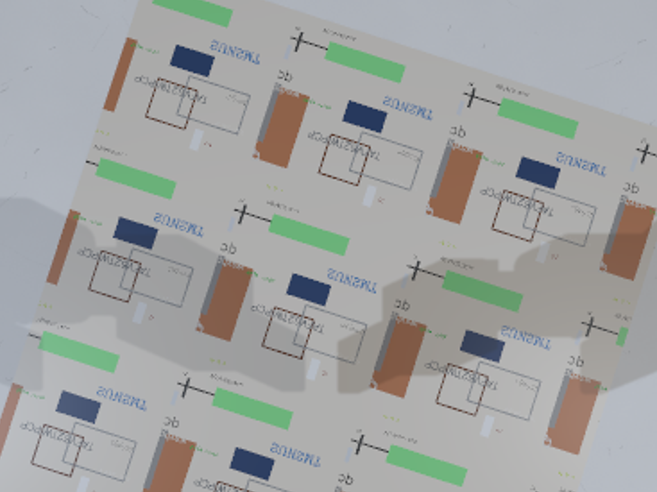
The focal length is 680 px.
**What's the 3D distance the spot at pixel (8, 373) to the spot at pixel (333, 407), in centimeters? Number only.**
12.1

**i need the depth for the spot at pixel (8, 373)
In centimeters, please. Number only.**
24.7

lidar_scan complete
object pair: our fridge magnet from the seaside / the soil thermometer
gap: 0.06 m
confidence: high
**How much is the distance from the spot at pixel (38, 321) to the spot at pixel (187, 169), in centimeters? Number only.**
7.8

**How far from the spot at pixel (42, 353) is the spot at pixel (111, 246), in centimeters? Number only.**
4.7

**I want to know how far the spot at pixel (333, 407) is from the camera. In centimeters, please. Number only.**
25.2

